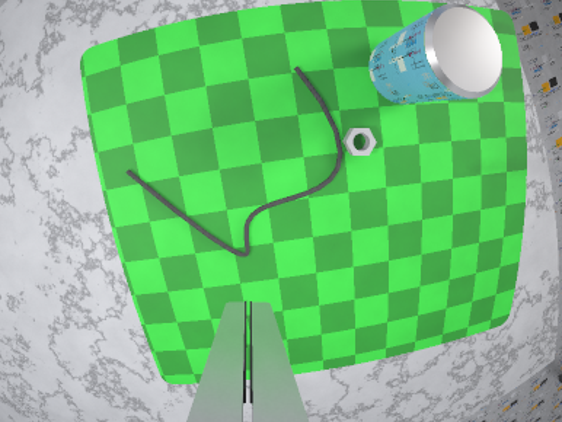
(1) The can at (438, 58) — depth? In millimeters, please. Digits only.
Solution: 181
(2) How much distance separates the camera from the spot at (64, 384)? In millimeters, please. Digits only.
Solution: 371
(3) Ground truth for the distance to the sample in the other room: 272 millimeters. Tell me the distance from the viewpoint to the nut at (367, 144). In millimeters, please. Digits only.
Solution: 305
